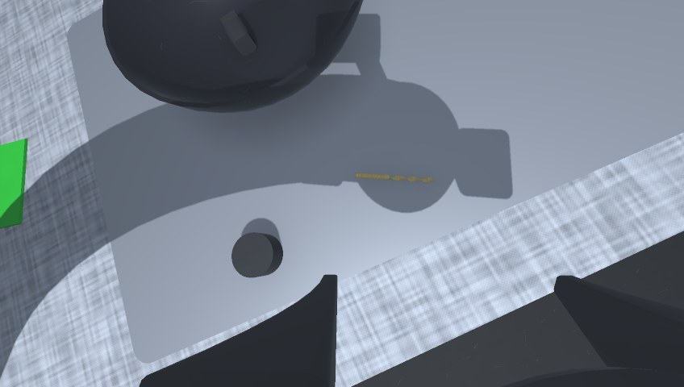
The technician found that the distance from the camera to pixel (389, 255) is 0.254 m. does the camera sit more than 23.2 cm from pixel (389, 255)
yes
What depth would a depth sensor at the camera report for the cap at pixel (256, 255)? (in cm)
25.1 cm
